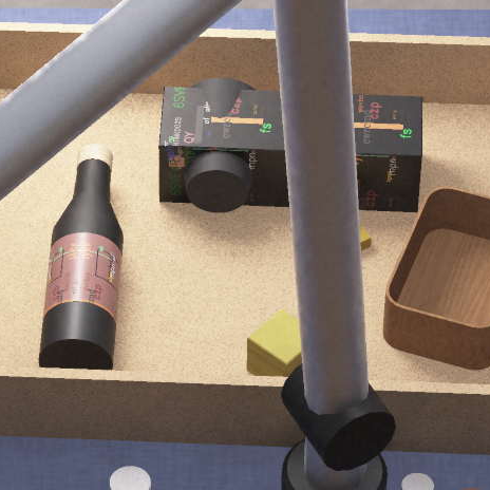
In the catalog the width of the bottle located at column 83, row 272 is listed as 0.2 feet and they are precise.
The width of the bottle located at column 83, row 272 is 0.2 feet.
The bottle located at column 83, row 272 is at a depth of 8.5 feet.
